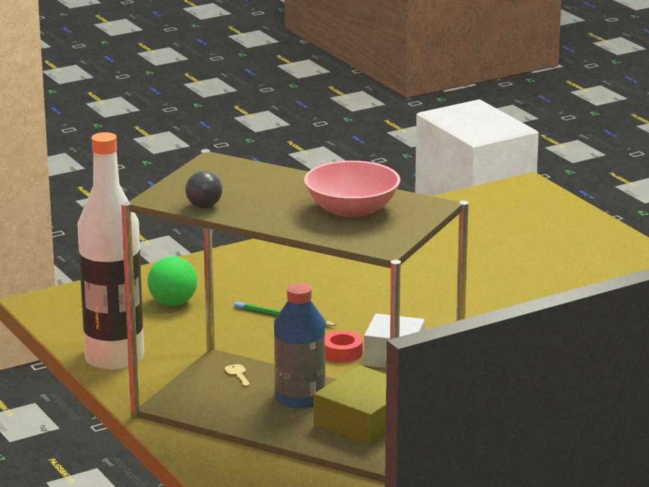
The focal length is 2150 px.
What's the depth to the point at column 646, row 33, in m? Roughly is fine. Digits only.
6.3
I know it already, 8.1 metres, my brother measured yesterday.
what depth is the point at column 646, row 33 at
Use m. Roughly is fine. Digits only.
8.1
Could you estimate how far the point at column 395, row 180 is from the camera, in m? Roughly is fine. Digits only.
3.2
